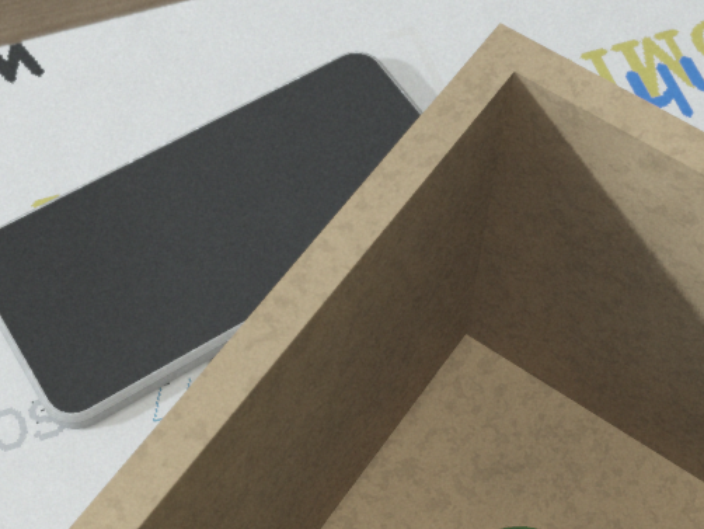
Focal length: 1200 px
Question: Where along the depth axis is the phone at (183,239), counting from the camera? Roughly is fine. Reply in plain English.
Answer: 0.35 metres or so.

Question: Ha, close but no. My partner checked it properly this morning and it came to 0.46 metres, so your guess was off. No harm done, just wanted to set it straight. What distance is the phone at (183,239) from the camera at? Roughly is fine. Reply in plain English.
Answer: That's given as 0.46 metres.

